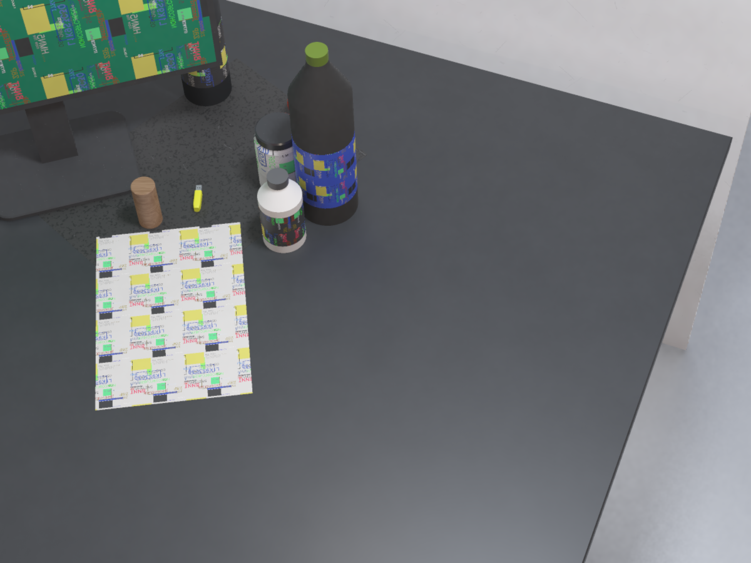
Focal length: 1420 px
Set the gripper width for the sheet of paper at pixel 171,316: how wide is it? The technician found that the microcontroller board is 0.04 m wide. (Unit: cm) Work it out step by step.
Depth ≈ 198.0 cm
Edges: (95, 321), (246, 310)
Size in the image = √((246 - 95)² + (321 - 310)²) = 151 px
True size = depth × size in the image / focal length = 198.0 × 151 / 1420 = 21.1 cm
